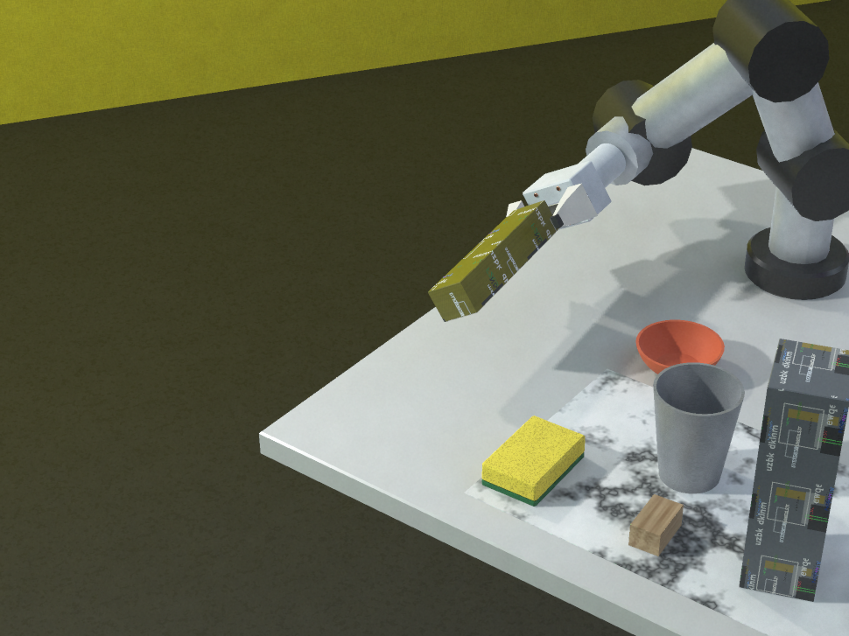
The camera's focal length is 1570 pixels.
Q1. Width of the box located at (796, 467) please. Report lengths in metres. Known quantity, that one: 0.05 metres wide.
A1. 0.05 metres

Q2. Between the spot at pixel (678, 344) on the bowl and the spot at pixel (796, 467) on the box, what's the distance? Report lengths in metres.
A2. 0.31 metres

